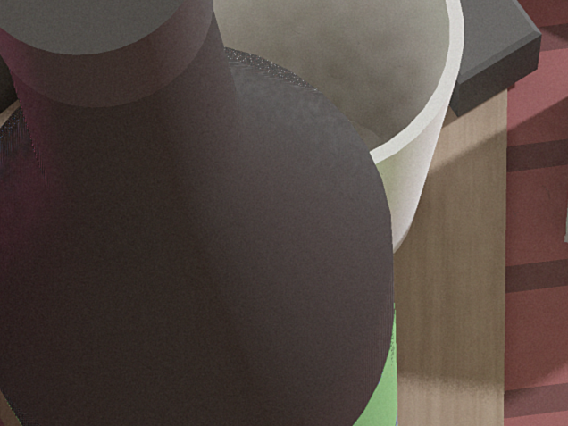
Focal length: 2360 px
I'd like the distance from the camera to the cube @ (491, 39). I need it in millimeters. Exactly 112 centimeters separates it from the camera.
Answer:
1120
